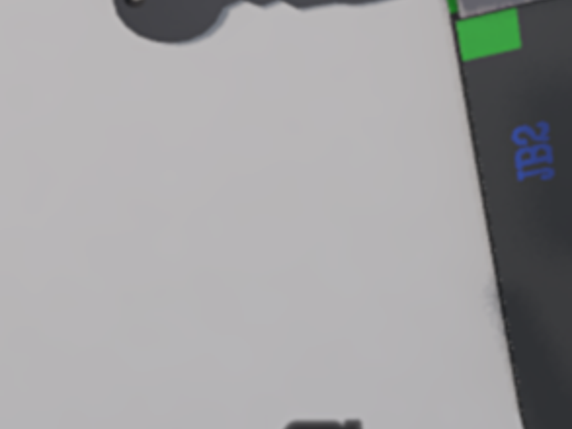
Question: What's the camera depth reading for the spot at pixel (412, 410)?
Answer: about 301 mm

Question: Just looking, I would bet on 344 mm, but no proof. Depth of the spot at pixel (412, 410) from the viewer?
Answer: about 301 mm

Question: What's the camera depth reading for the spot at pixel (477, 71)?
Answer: about 202 mm

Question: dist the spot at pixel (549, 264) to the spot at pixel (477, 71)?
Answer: about 56 mm

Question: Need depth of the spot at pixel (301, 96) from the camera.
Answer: about 224 mm

